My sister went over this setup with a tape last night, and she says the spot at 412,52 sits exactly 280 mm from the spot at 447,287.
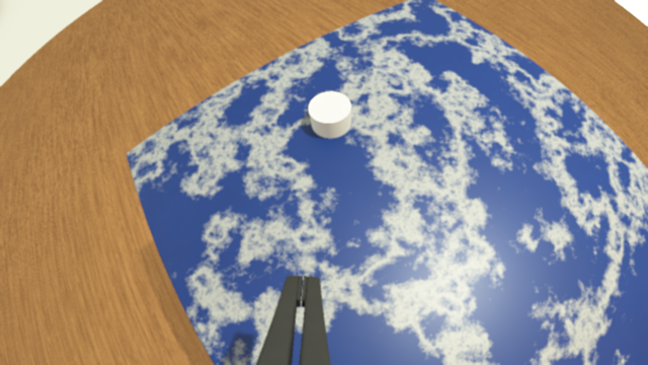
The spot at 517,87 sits 309 mm from the camera.
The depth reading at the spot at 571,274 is 201 mm.
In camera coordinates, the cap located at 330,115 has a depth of 276 mm.
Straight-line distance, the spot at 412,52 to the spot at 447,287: 280 mm.
